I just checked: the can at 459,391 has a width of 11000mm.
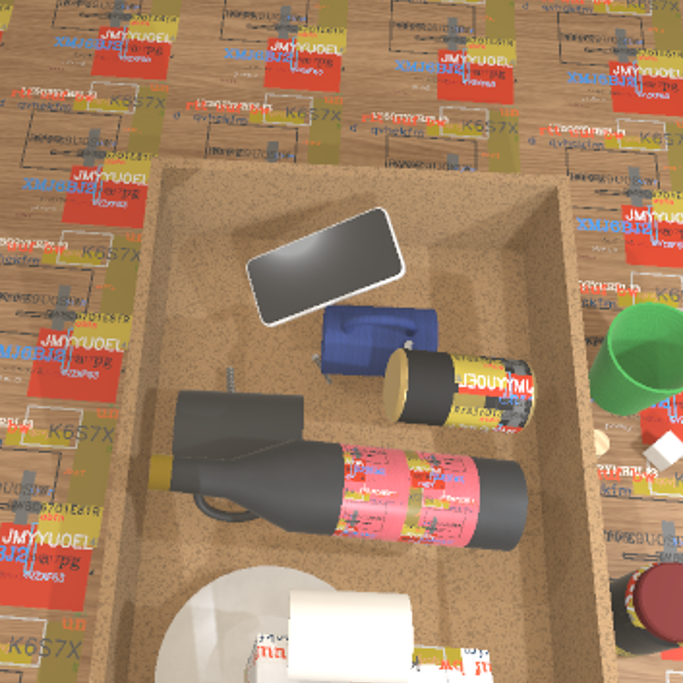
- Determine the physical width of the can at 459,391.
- Roughly 62mm. The 11000mm figure must have the wrong number or unit.
